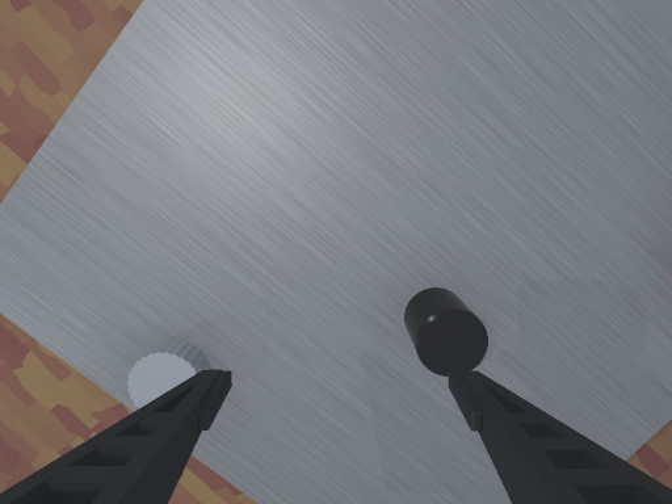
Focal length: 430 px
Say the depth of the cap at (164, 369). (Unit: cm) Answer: Its depth is about 22 centimetres.
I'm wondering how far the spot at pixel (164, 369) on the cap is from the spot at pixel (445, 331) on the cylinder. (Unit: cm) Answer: Close to 14.3 centimetres.
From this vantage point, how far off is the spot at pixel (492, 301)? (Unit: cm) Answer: Close to 23 centimetres.
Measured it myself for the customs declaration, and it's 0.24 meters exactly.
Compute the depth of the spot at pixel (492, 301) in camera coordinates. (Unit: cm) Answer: From what you told me, 24 centimetres.
